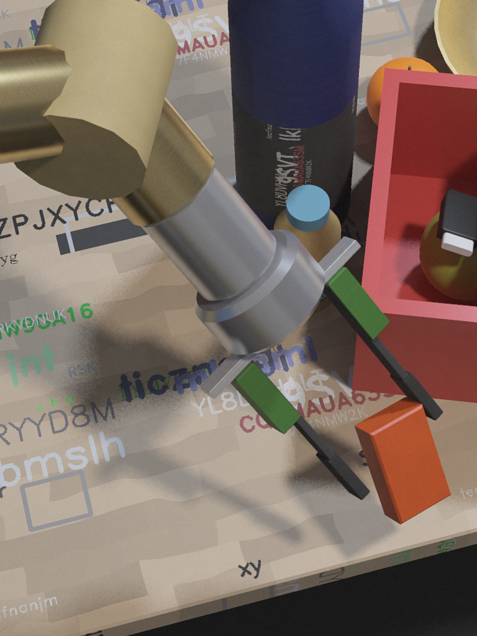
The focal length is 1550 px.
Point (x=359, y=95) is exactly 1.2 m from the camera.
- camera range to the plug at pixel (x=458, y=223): 1.036 m.
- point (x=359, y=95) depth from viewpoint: 1.2 m.
